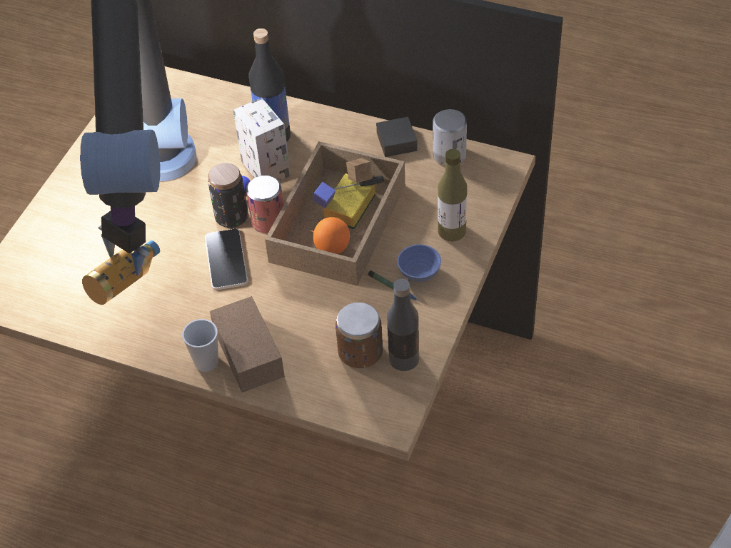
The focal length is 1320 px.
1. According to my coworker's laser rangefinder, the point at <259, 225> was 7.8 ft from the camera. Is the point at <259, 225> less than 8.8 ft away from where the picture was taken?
Yes.
